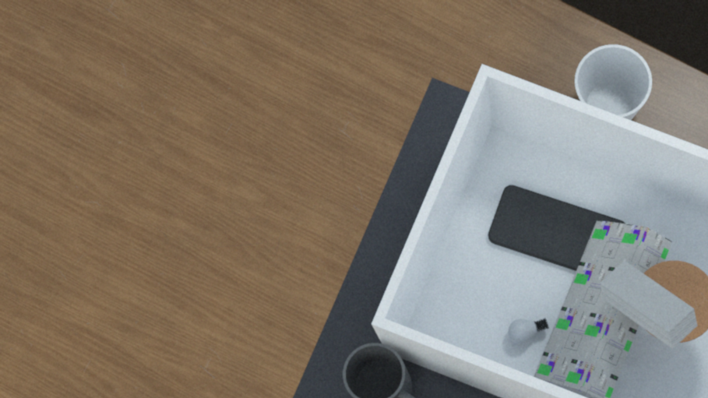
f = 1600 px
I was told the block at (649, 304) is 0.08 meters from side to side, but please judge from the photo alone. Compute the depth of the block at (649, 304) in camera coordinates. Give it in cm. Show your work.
Real size ≈ 4.5 cm
Endpoints: (636, 321), (661, 286)
Size in the image = √((661 - 636)² + (321 - 286)²) = 43 px
Distance from the camera = focal length · real size / size in the image = 1600 · 4.5 / 43 = 167.4 cm
